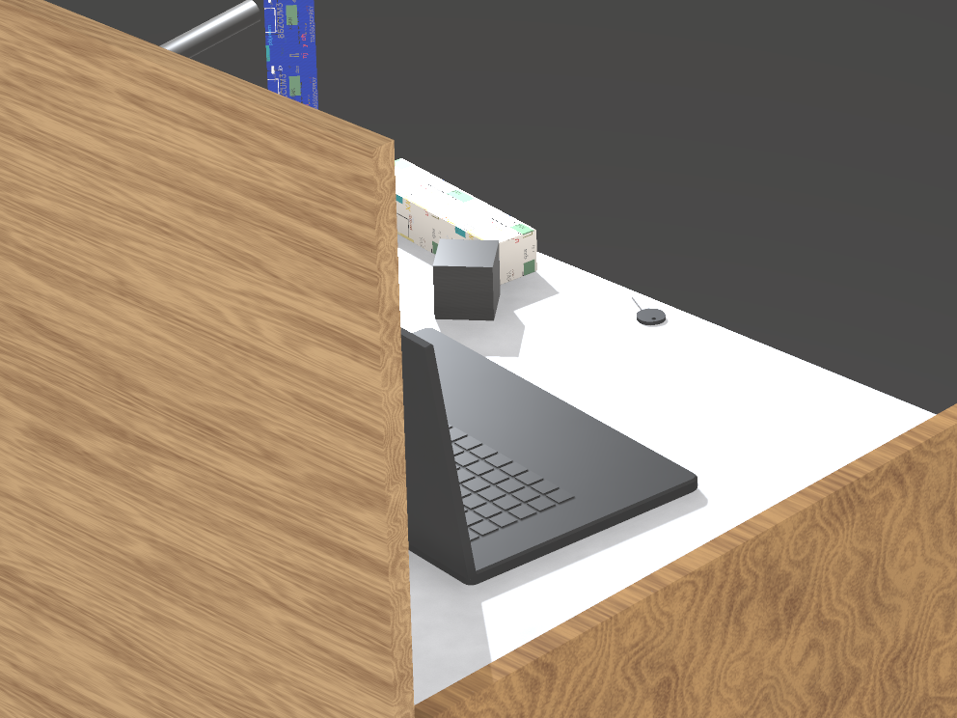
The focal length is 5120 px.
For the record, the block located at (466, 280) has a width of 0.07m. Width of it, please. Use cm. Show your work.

True size ≈ 7.0 cm (given)
So the width is 7.0 cm.
